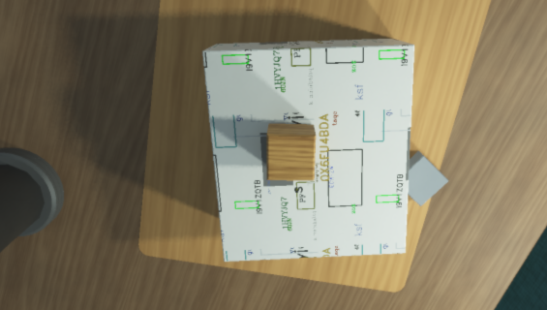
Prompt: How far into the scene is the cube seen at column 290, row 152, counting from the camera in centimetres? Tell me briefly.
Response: Roughly 36.9 centimetres.

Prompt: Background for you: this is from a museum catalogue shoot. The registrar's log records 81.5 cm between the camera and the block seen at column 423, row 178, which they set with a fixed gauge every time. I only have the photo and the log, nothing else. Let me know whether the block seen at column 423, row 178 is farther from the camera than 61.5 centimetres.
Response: Yes

